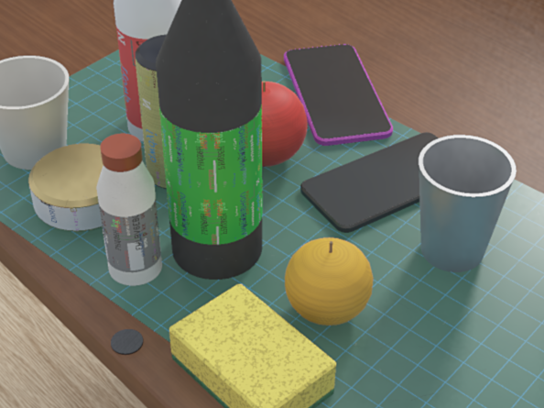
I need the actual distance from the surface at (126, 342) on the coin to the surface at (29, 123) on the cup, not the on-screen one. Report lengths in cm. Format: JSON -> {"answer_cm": 23.1}
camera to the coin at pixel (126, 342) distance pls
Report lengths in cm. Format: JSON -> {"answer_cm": 76.2}
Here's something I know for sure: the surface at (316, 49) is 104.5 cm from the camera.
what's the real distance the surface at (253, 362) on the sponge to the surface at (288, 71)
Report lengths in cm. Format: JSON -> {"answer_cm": 41.6}
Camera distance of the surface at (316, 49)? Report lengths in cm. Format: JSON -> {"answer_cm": 104.5}
